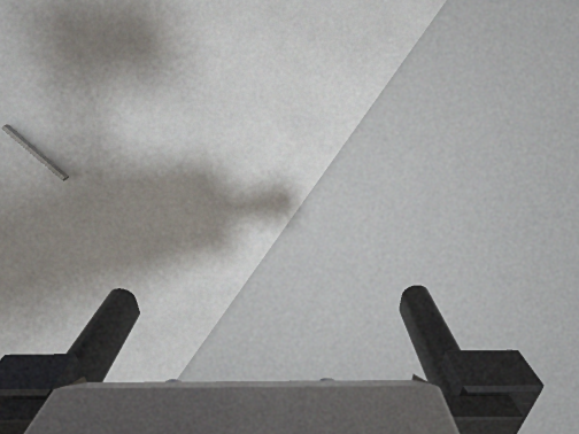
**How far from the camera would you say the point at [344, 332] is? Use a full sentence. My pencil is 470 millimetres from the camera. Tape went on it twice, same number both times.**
The distance between the lens and the point at [344, 332] is 272 millimetres.

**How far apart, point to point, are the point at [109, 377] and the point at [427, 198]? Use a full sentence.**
The direct distance between the point at [109, 377] and the point at [427, 198] works out to 294 millimetres.

